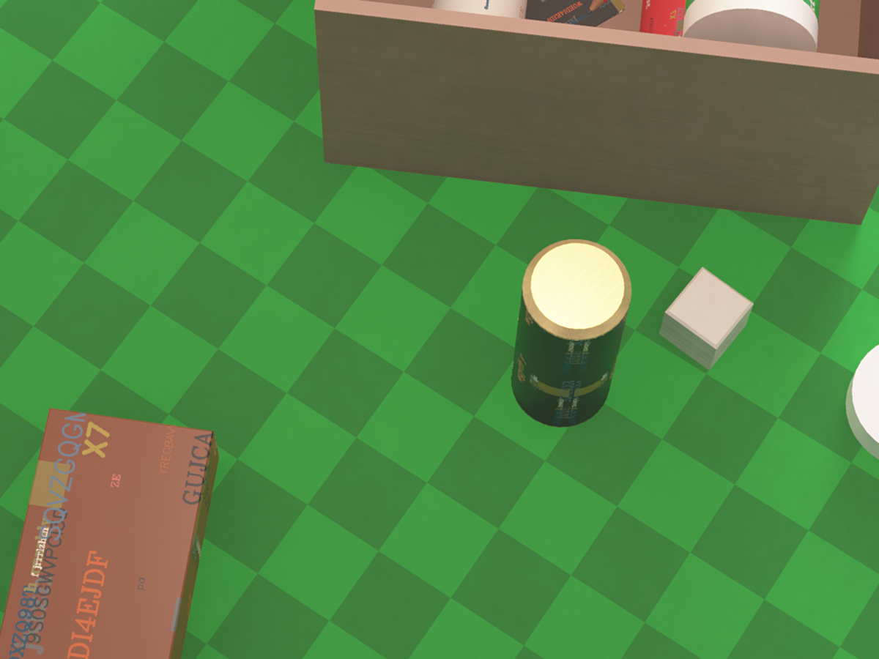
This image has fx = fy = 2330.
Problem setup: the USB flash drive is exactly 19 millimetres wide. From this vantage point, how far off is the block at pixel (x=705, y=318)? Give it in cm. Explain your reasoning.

Physical span ≈ 3.8 cm
Edges: (676, 297), (734, 339)
Span in pixels = √((734 − 676)² + (339 − 297)²) = 72 px
Depth = focal length × physical span ÷ span in pixels = 2330 × 3.8 ÷ 72 = 123.0 cm
